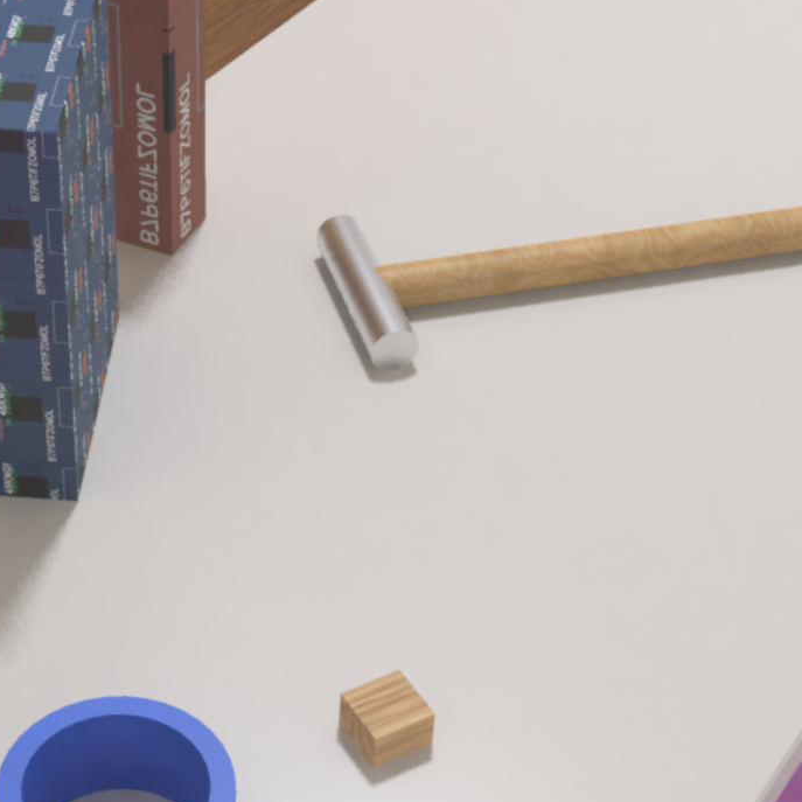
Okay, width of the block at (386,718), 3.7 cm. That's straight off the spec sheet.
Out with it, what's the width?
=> 3.7 cm
